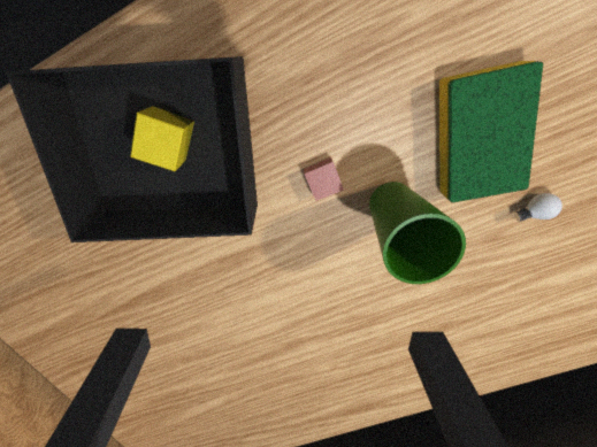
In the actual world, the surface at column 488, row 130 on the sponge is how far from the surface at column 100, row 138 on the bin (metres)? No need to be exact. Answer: around 0.37 meters
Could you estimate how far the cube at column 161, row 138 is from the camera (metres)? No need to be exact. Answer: around 0.3 meters
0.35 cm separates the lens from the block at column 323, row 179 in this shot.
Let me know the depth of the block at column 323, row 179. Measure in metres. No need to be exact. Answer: That 0.35 cm doesn't fit this picture. I'd estimate 0.35 meters.
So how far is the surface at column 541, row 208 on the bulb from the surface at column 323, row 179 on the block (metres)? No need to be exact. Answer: around 0.22 meters
